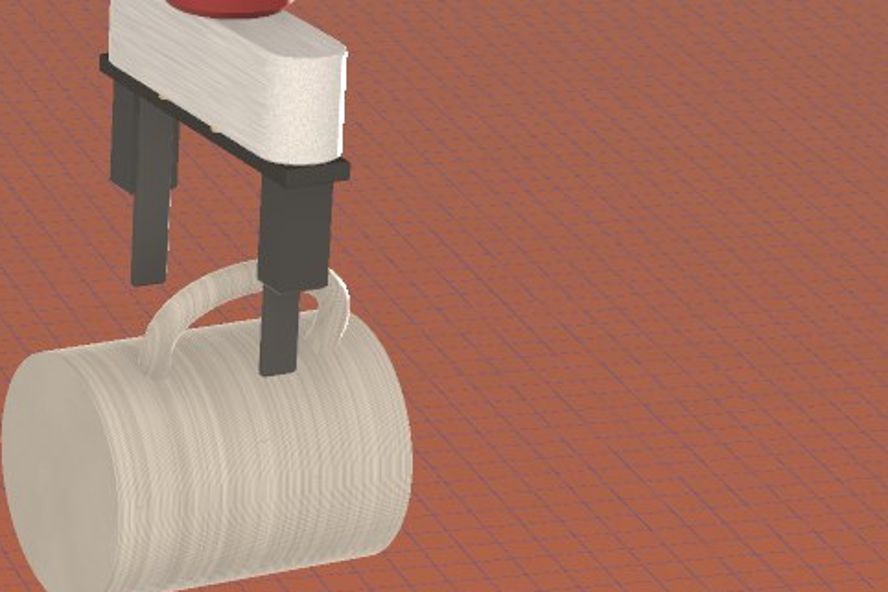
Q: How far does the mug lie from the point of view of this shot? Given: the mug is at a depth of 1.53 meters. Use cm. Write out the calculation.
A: Depth = 153.0 cm (your figure)
There's nothing to calculate: the depth is 153.0 cm.
